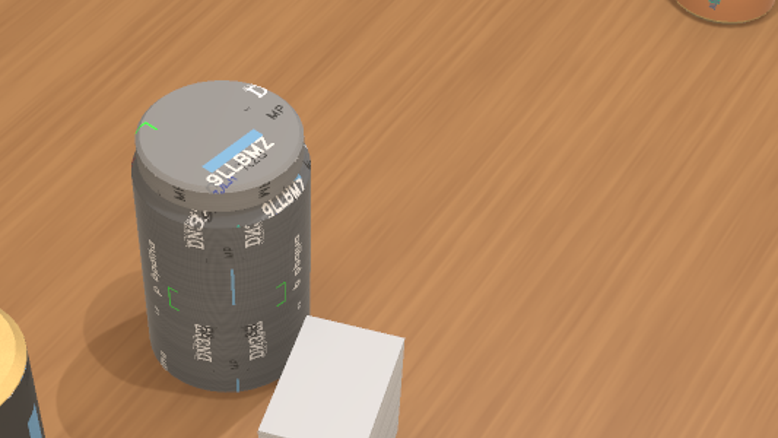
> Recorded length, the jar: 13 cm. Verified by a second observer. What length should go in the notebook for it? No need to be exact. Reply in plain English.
13 cm, as you mentioned.
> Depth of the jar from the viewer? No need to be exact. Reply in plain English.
It's 57 cm away.
